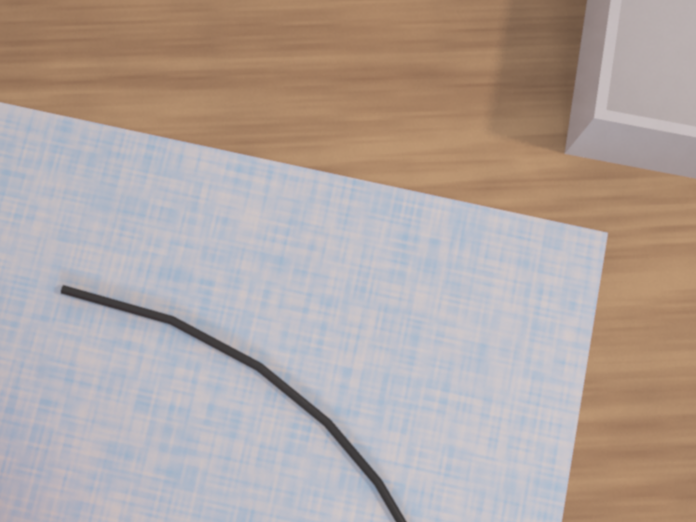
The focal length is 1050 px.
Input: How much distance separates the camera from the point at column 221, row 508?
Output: 454 millimetres
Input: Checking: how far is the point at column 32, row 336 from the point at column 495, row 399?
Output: 208 millimetres
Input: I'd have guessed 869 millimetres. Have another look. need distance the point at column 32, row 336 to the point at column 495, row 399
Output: 208 millimetres
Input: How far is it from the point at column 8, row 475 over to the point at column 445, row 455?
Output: 190 millimetres
